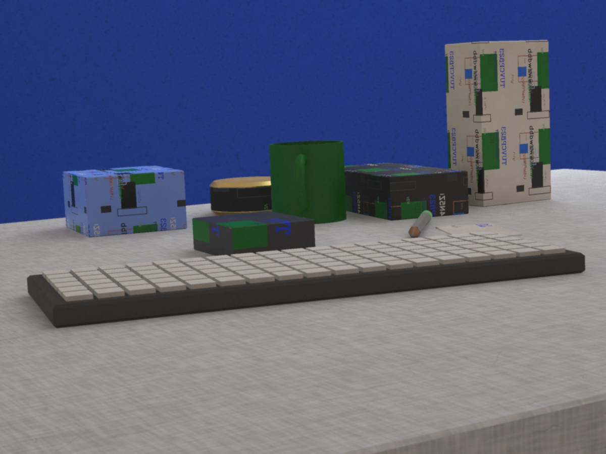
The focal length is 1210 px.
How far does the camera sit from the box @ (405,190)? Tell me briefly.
1169 mm from the camera.
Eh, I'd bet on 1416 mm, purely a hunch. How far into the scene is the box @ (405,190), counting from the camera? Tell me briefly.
Around 1169 mm.
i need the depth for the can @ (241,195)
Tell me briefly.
That's 1259 mm.
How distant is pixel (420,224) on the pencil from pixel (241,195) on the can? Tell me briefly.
About 266 mm.
